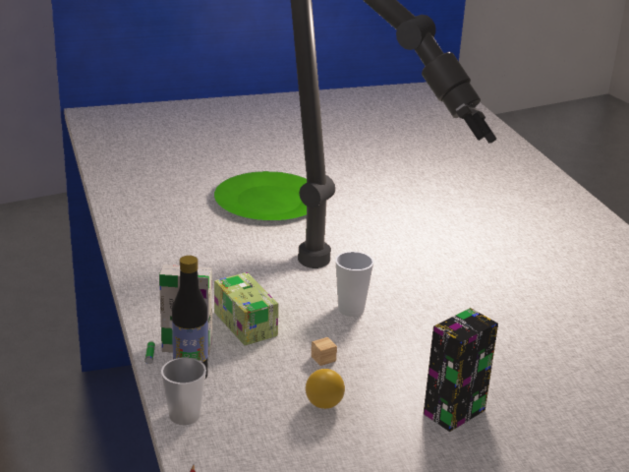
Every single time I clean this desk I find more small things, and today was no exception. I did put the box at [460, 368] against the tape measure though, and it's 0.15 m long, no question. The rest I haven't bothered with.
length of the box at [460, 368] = 0.15 m
